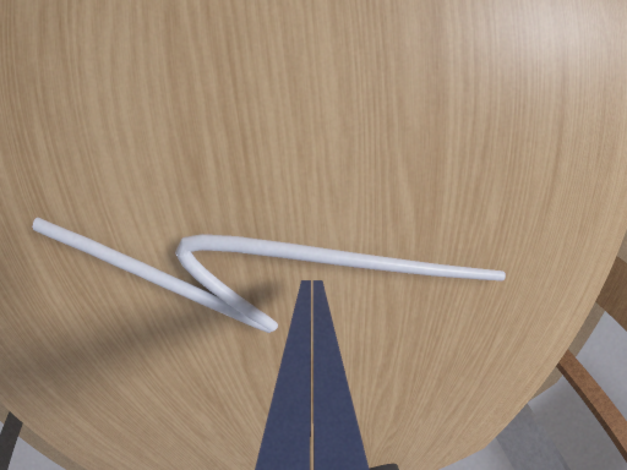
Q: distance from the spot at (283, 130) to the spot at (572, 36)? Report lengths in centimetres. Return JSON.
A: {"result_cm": 17.6}
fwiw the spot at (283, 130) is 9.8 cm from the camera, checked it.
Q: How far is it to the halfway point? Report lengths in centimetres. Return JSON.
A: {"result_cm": 4.9}
